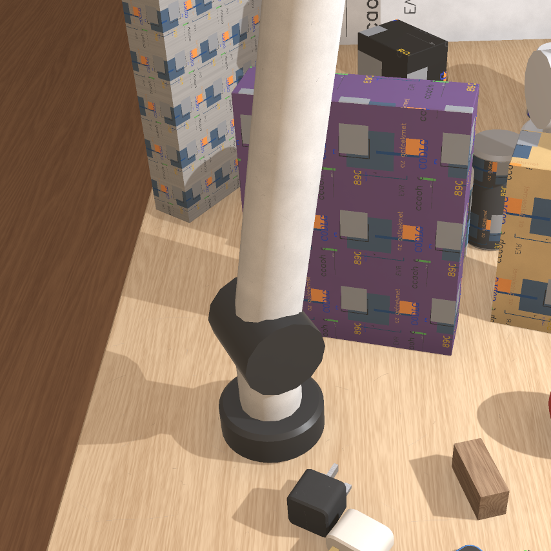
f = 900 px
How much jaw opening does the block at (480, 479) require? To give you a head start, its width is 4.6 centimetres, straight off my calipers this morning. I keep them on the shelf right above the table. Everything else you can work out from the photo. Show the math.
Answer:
Real size ≈ 4.6 cm (given)
There's nothing to calculate: the width is 4.6 cm.
